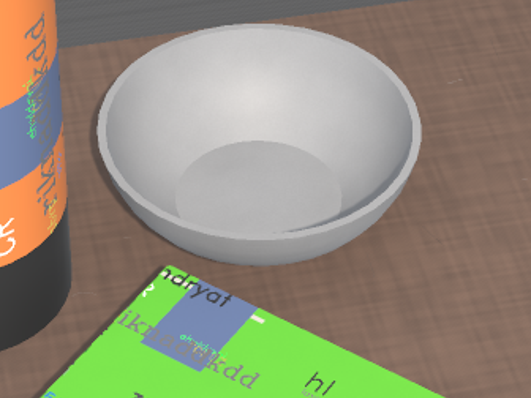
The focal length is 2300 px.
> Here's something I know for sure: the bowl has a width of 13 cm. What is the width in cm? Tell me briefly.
The bowl has a width of 13 cm.
